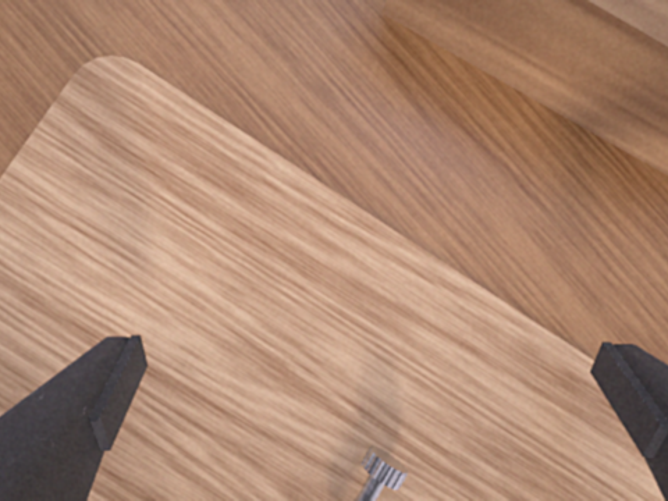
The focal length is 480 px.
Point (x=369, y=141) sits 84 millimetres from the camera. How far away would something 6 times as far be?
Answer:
504 millimetres
